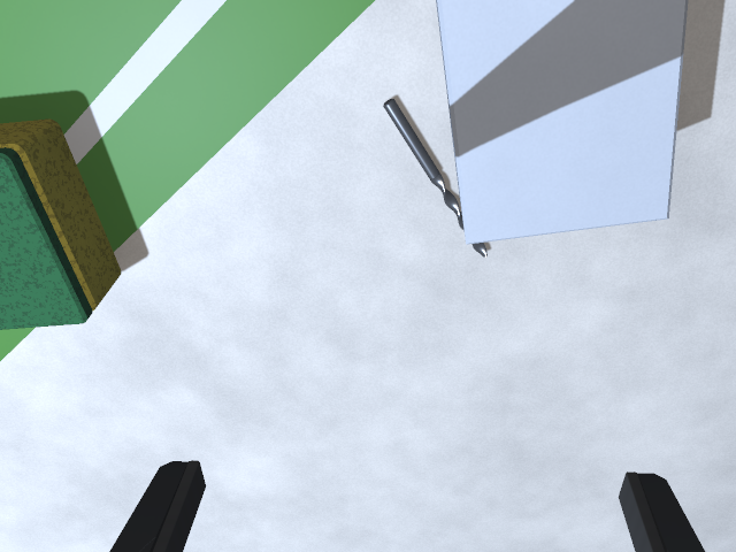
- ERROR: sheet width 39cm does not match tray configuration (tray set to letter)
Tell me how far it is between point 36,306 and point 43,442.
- Measured in 3D, the distance from point 36,306 to point 43,442 is 11.7cm.
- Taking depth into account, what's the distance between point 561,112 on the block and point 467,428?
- As the crow flies, point 561,112 on the block to point 467,428 is 16.7cm.
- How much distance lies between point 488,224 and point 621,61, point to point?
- The straight-line distance between point 488,224 and point 621,61 is 5.1cm.
